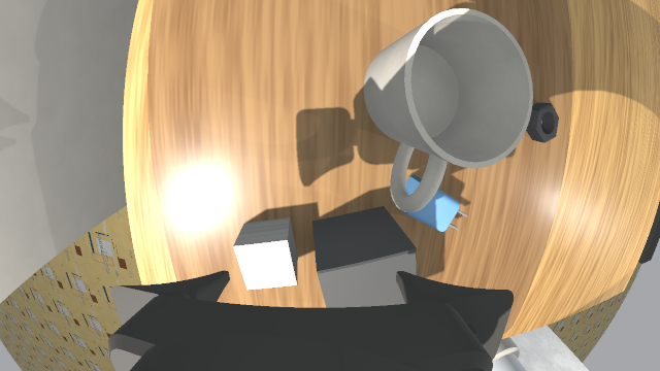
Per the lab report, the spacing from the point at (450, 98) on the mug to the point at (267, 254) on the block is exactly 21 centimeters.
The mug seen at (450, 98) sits 22.3 centimeters from the camera.
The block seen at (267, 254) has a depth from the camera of 20.5 centimeters.
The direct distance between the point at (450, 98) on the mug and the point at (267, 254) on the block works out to 21 centimeters.
